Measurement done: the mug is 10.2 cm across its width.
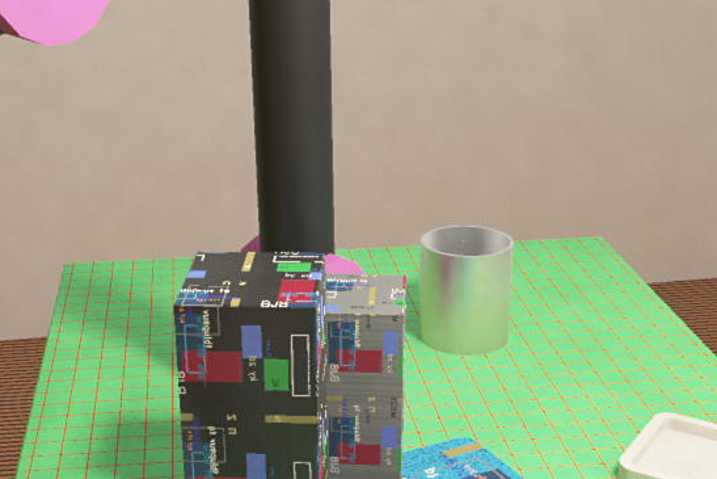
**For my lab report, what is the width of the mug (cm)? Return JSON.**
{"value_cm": 10.2}

